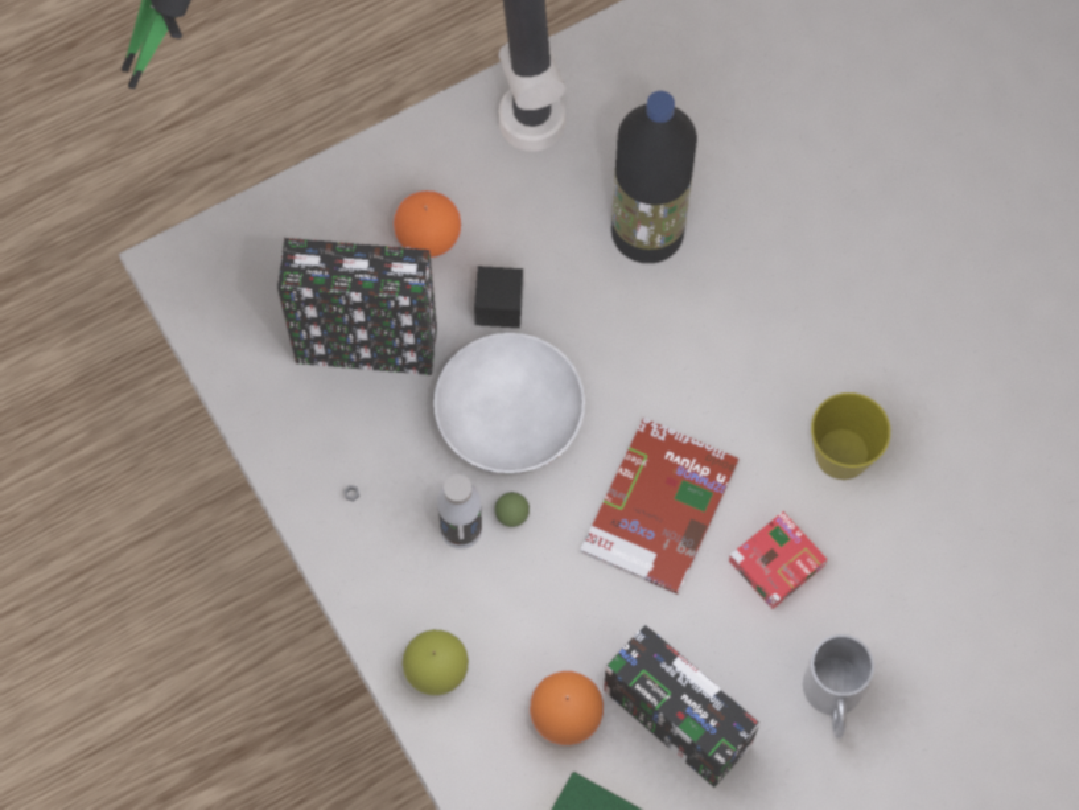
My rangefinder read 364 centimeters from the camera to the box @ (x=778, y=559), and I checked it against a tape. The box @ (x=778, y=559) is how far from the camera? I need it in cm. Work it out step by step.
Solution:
Distance ≈ 364.0 cm (as stated)
So the depth is 364.0 cm.
